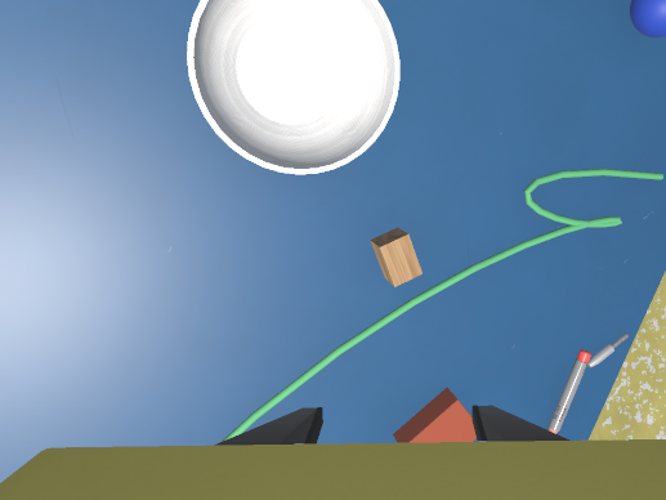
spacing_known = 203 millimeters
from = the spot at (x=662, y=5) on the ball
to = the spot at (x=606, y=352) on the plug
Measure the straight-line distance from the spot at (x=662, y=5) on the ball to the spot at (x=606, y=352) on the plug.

203 millimeters.

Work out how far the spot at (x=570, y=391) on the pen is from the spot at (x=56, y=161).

Roughly 303 millimeters.

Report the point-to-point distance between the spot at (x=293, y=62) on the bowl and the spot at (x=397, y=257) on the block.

Roughly 102 millimeters.

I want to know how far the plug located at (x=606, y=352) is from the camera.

Roughly 335 millimeters.

